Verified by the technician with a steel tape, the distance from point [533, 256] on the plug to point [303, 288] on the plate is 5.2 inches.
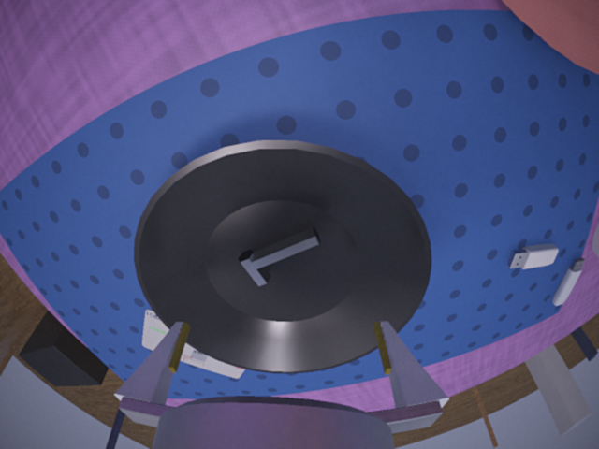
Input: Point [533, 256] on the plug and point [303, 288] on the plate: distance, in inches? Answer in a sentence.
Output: Point [533, 256] on the plug and point [303, 288] on the plate are 5.2 inches apart.
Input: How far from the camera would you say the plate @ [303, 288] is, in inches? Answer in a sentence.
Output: Along the camera's viewing axis, the plate @ [303, 288] is 5.4 inches out.
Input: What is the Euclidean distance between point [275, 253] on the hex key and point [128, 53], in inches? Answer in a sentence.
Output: Measured in 3D, the distance from point [275, 253] on the hex key to point [128, 53] is 4 inches.
